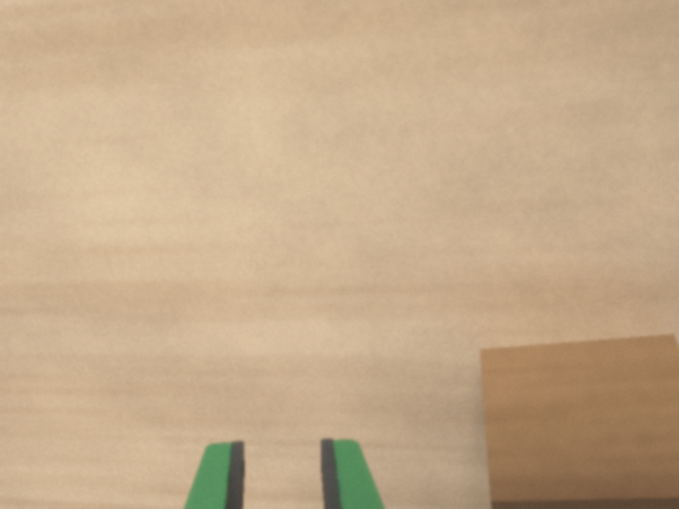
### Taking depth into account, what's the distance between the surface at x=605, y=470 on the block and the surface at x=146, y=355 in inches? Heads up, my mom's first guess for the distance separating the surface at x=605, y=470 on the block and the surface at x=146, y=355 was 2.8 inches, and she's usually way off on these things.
3.3 inches

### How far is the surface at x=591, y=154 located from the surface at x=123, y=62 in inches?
2.8 inches

